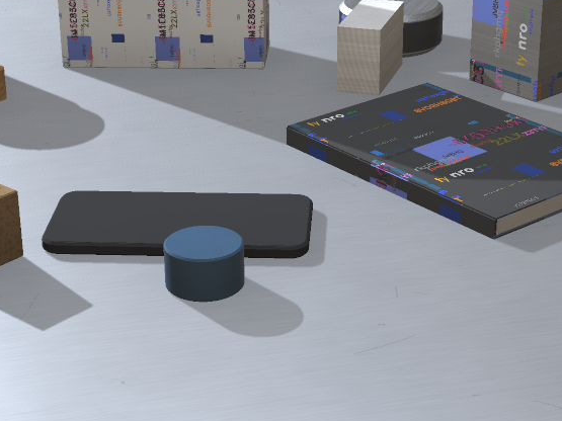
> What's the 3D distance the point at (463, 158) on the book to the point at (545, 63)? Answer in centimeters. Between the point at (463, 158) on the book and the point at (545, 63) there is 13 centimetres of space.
Using the given value, 13 centimetres.
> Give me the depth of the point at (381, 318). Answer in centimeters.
That's 64 centimetres.
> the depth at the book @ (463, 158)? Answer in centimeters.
The depth is 77.2 centimetres.
